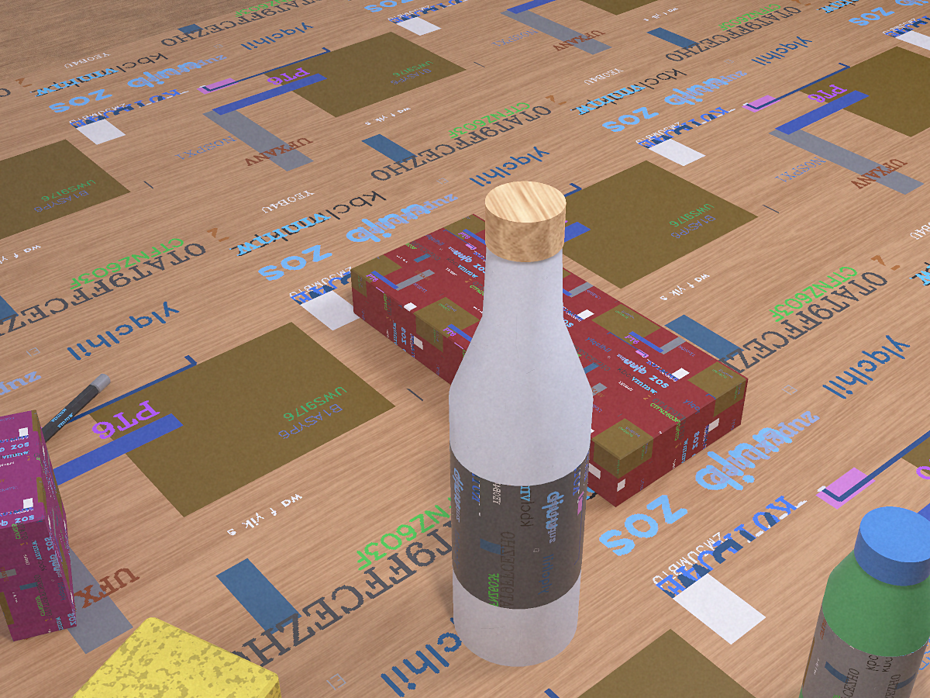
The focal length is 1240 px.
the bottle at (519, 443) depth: 19.3 inches
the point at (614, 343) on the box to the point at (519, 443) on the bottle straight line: 9.2 inches
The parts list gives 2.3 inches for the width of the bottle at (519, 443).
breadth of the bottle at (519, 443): 2.3 inches
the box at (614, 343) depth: 28.4 inches
